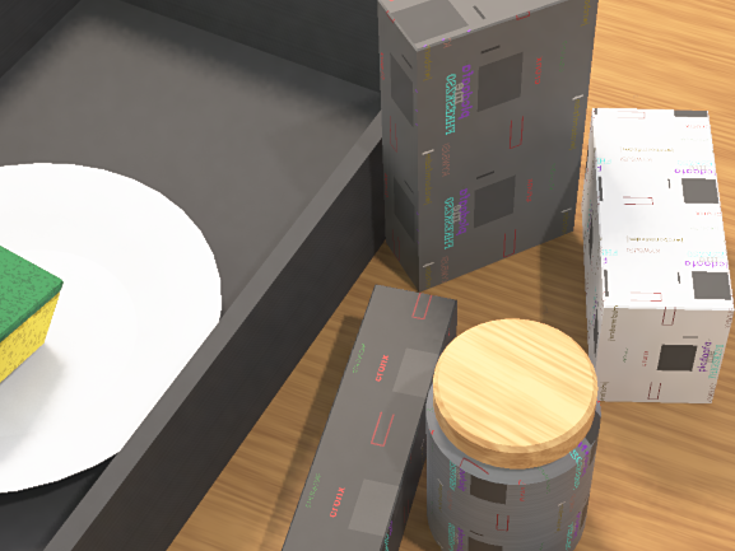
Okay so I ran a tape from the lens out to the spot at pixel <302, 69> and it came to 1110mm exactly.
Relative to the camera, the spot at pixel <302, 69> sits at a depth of 1110mm.
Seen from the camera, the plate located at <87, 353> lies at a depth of 941mm.
